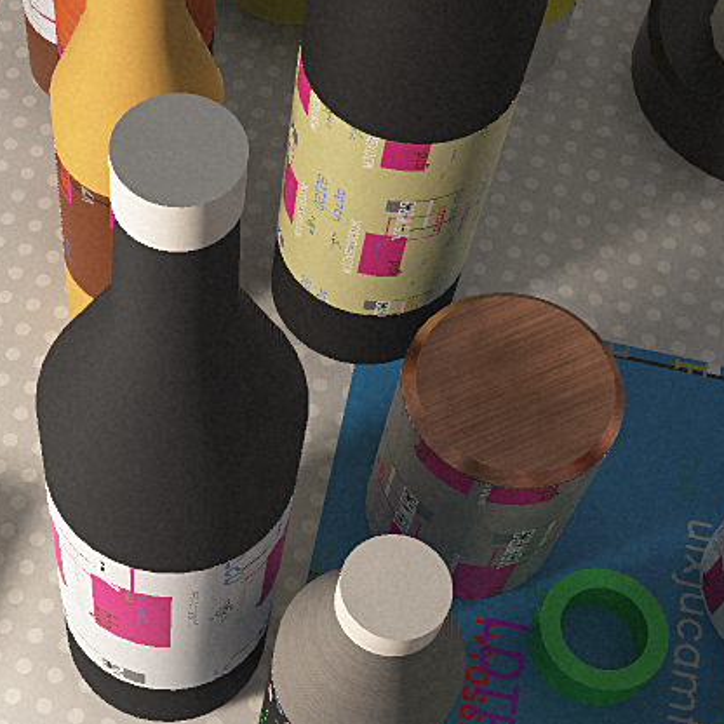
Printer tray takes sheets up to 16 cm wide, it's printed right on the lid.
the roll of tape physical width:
4.6 cm
